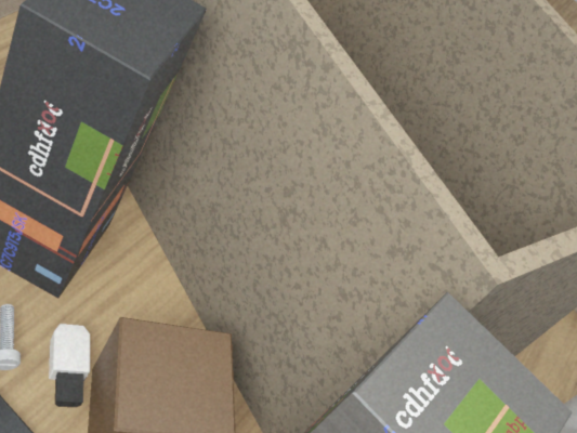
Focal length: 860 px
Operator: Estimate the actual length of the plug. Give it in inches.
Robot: 1.9 in
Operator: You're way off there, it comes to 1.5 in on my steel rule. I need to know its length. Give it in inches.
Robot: 1.5 in
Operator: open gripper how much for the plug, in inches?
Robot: 0.7 in
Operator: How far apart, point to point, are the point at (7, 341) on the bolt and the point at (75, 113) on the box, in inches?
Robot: 4.7 in
